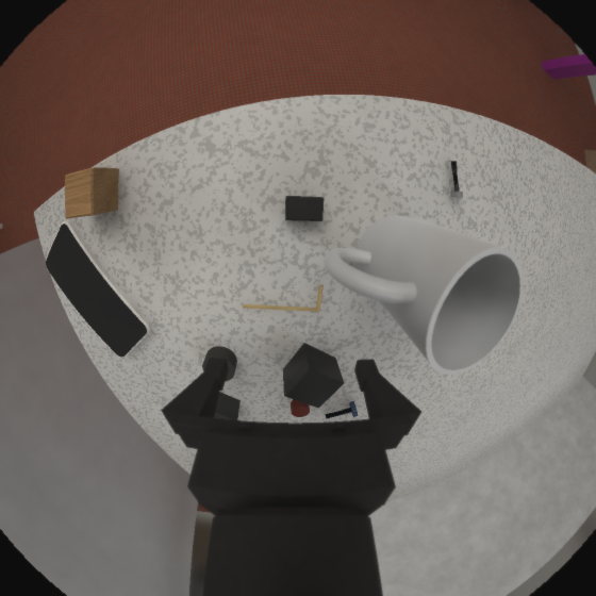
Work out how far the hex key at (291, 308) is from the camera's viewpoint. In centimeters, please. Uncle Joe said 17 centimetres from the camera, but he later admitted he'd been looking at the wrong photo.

The range from the camera to the hex key at (291, 308) is 19 centimetres.

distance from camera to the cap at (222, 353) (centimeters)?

The z-distance from the camera to the cap at (222, 353) is 20 centimetres.

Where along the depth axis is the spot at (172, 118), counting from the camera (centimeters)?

Relative to the camera, the spot at (172, 118) sits at a depth of 72 centimetres.

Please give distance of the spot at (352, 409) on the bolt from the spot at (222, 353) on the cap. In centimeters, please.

The direct distance between the spot at (352, 409) on the bolt and the spot at (222, 353) on the cap works out to 16 centimetres.

